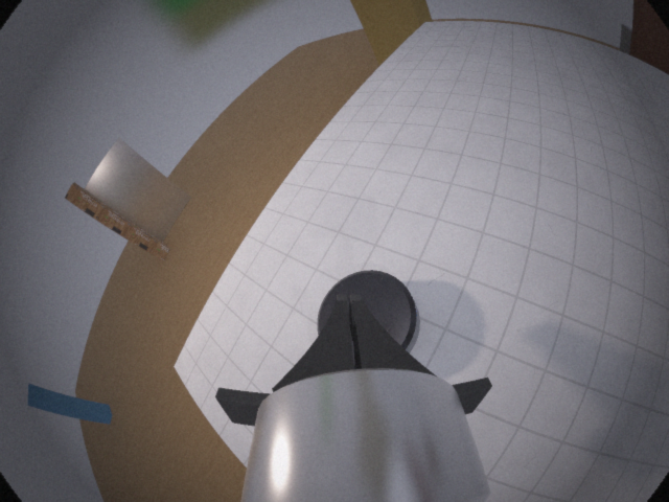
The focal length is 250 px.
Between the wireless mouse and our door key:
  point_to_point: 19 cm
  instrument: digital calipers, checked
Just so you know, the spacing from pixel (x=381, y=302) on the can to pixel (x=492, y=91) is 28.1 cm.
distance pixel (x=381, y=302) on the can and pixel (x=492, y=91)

28.1 cm

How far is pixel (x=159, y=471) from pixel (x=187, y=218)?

180 cm

